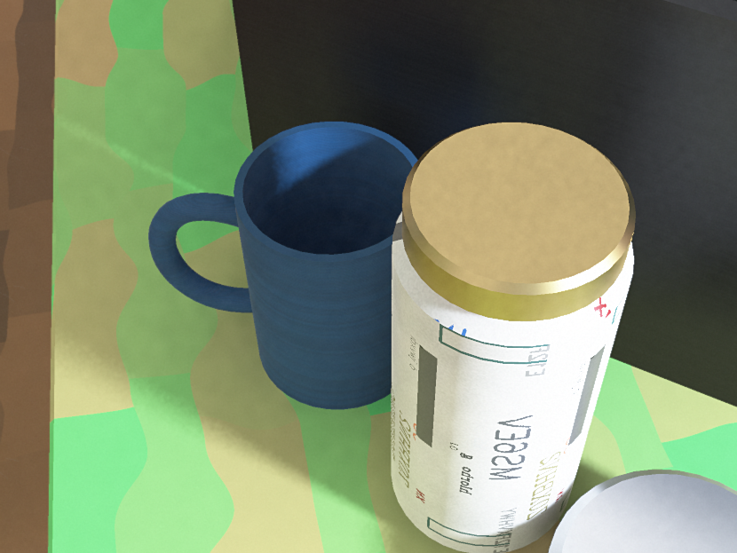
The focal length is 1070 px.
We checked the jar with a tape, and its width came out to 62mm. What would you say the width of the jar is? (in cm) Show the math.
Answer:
Real size: about 6.2 cm, as given
There's nothing to calculate: the width is 6.2 cm.
